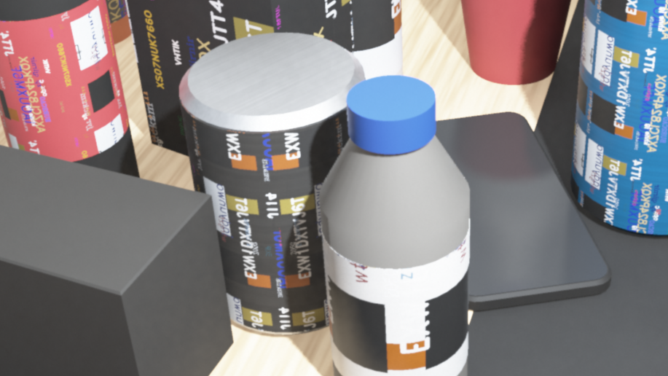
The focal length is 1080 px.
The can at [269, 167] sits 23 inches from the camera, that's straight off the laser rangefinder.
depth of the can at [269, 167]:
23 inches.
